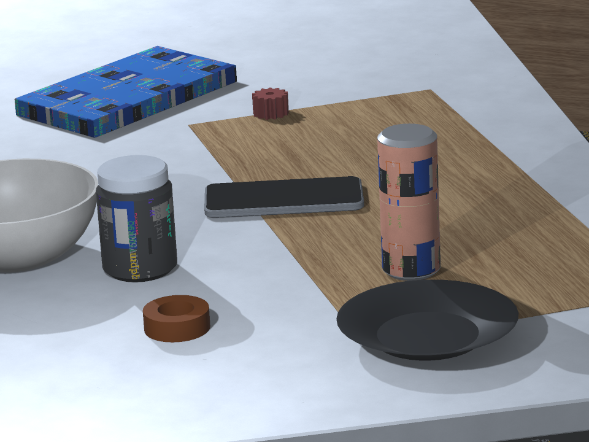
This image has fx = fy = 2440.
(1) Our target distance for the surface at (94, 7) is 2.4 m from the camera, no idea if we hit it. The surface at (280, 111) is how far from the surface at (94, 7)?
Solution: 0.49 m
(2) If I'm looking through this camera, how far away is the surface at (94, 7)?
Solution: 3.02 m
